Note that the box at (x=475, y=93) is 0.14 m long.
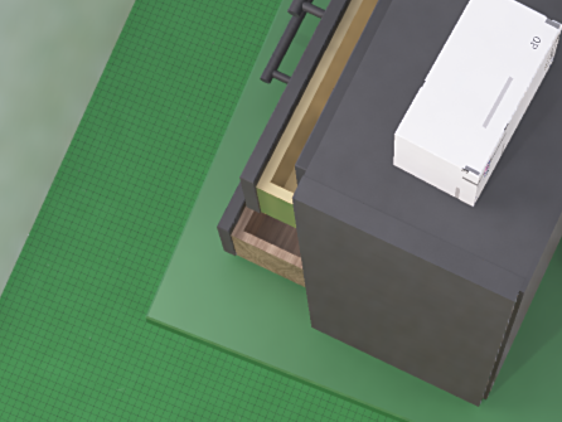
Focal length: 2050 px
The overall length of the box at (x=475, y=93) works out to 0.14 m.
